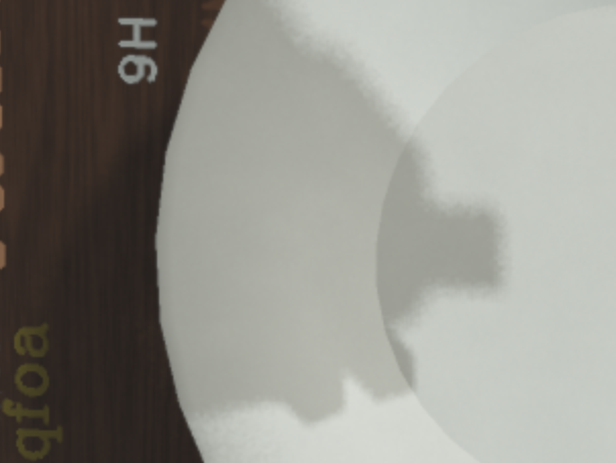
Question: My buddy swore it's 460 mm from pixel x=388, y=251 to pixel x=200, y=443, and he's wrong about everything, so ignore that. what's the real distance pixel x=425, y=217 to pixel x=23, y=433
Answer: Straight line: 105 mm.

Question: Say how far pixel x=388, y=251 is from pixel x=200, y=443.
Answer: Close to 55 mm.

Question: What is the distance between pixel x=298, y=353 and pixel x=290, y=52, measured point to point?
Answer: That's roughly 61 mm.

